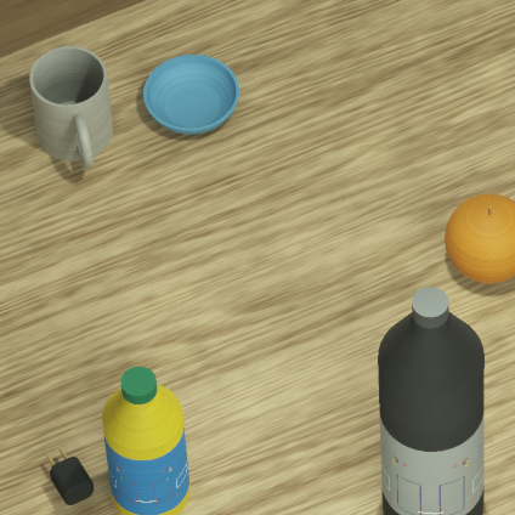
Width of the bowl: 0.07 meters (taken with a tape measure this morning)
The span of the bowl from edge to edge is 0.07 meters.
